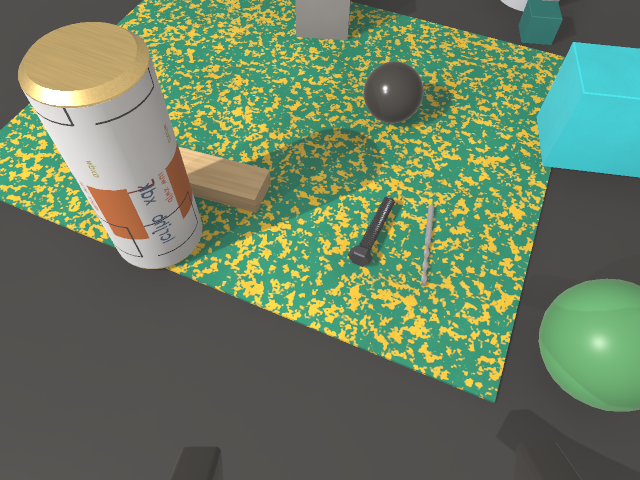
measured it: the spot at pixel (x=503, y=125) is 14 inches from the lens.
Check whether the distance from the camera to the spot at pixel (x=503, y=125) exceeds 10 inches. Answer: yes
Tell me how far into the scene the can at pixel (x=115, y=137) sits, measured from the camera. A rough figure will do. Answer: The depth is 8 inches.
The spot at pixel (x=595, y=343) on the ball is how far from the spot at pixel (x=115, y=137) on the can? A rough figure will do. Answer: It comes to 8 inches.
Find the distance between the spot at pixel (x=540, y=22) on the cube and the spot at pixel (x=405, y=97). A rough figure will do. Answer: I get 6 inches.
